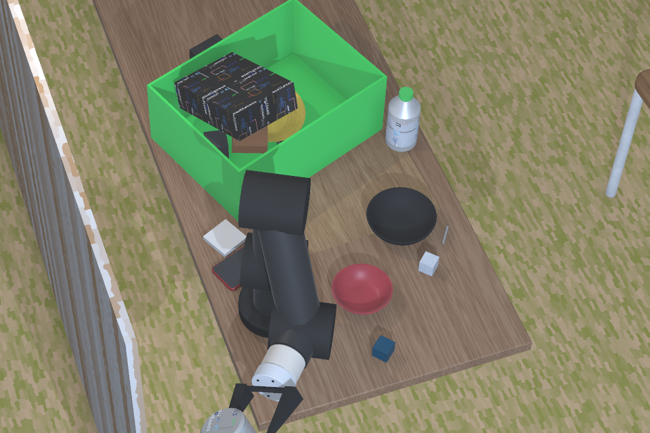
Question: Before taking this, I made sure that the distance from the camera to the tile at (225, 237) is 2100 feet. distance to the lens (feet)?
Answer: That 2100 feet doesn't fit this picture. I'd estimate 10.8 feet.

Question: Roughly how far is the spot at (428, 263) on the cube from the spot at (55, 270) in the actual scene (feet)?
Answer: approx. 3.4 feet

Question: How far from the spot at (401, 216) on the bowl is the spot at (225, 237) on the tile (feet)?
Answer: approx. 1.2 feet

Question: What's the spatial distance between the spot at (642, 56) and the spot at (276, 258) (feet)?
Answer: approx. 6.8 feet

